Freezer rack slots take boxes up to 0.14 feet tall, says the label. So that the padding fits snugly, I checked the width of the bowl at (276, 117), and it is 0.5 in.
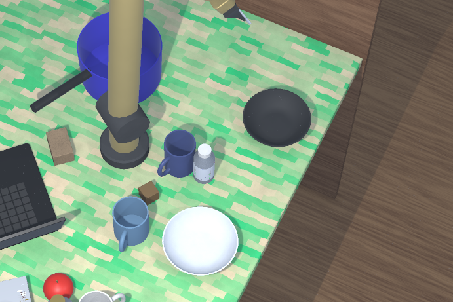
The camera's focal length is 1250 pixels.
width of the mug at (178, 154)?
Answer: 0.2 feet
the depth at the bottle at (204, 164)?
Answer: 9.2 feet
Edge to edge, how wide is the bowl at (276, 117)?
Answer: It looks closer to 0.5 feet, so I'd double-check that 0.5 in.
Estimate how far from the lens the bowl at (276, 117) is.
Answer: 9.7 feet
